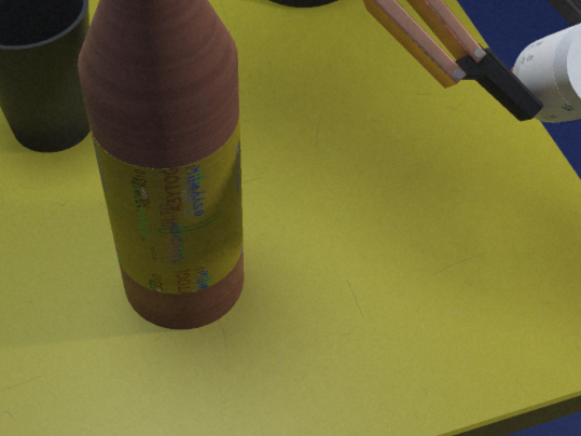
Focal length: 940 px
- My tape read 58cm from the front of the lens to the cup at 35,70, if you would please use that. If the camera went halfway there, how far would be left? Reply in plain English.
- That comes to 29cm.
